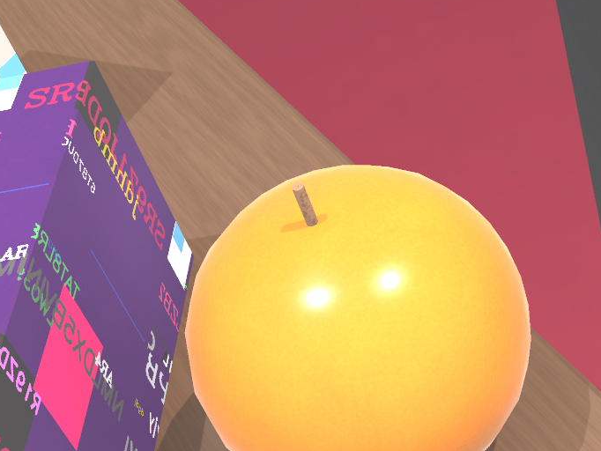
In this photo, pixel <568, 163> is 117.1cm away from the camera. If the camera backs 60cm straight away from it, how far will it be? 177.1cm
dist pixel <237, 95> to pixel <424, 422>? 16.3cm
